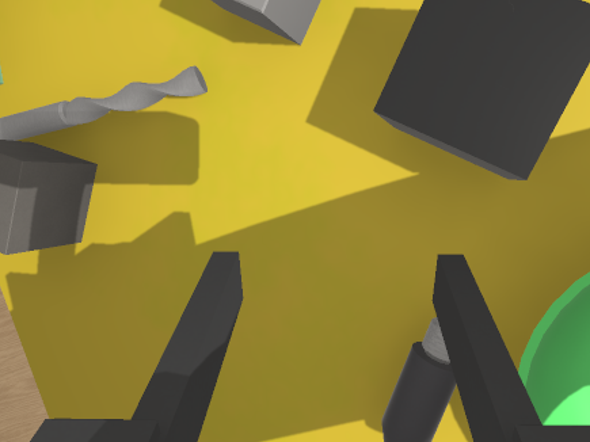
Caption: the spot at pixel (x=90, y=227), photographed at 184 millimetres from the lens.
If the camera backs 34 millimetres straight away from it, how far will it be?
It works out to 218 millimetres.

